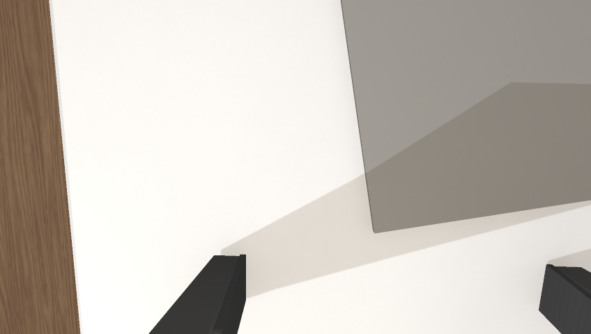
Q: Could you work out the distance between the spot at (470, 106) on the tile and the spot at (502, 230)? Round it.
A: Just about 4 cm.
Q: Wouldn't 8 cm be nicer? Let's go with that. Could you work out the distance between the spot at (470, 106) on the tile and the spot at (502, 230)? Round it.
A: About 4 cm.
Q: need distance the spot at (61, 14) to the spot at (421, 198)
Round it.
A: ~10 cm
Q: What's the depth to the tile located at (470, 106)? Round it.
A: It's 11 cm away.
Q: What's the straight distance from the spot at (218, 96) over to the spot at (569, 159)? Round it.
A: About 9 cm, straight-line.
